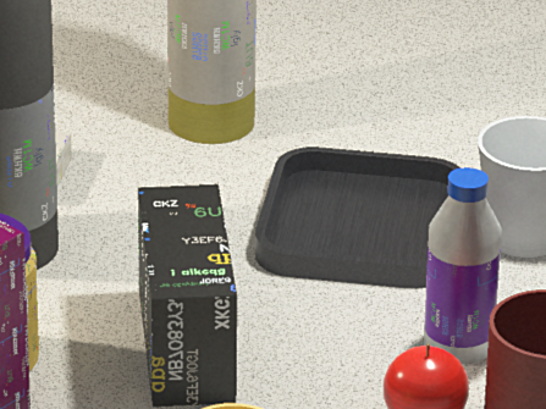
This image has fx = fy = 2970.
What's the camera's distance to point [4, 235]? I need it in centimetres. 213 centimetres.
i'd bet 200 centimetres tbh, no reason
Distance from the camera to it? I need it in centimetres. 213 centimetres.
